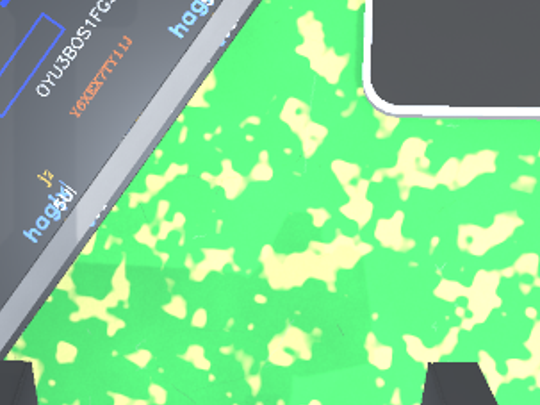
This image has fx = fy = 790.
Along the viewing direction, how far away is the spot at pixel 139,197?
Approximately 233 mm.

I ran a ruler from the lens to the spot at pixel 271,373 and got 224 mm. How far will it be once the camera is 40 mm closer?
Going by the figure you gave, it's 184 mm.

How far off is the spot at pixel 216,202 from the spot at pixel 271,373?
52 mm

